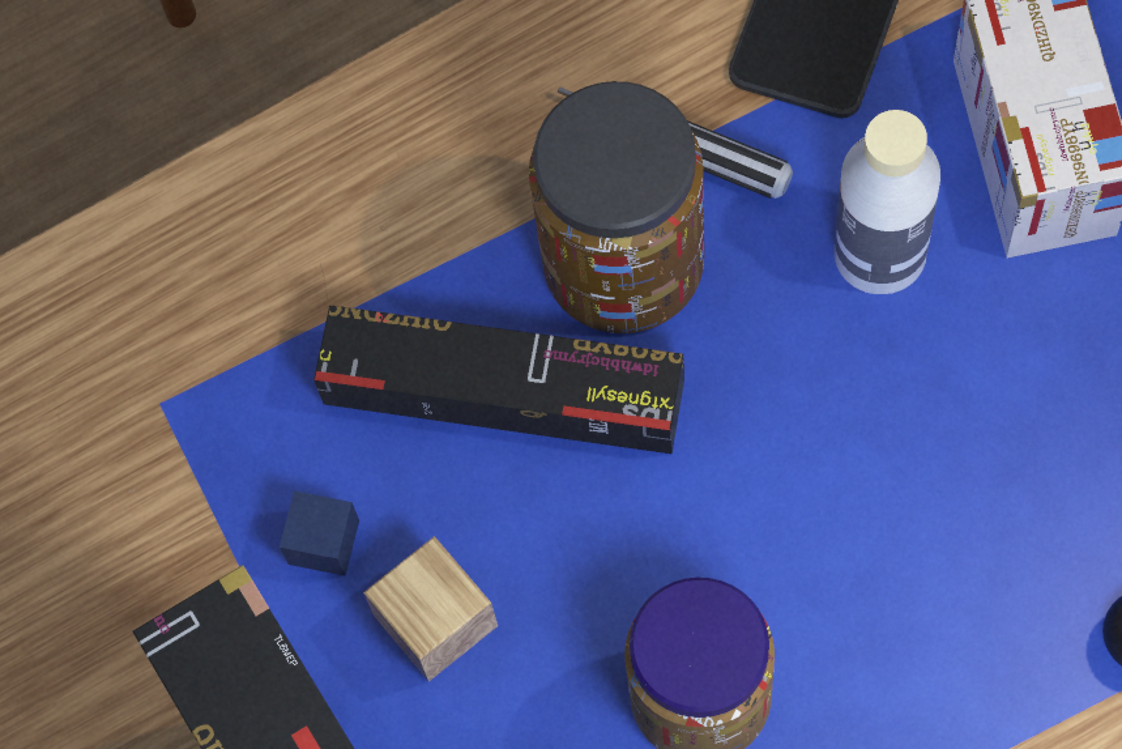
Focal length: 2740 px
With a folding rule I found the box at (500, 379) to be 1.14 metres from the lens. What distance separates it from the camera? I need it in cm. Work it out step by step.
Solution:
Distance = 114.0 cm (given)
No estimate is needed, so the answer is 114.0 cm.
